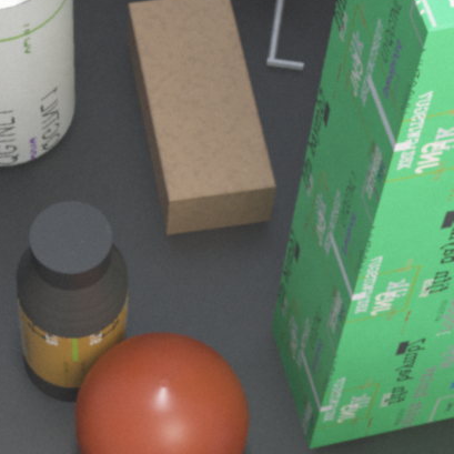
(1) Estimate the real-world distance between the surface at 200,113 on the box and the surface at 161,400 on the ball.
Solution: It comes to 15.4cm.
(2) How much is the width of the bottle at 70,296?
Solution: Something like 4.1cm.
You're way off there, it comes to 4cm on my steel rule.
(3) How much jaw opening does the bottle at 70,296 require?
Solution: The stated value is 4cm.
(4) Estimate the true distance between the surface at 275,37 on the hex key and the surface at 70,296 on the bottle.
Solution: Straight line: 20.9cm.
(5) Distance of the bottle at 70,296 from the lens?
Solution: That's 59.8cm.
